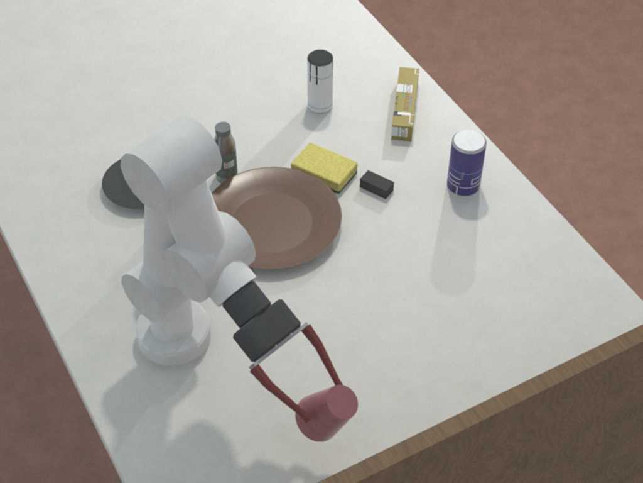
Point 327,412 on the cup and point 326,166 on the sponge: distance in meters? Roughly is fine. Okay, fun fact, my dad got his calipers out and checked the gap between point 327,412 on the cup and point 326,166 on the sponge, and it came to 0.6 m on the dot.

According to the information above, 0.6 m.

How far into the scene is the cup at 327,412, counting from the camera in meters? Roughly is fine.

1.5 m.

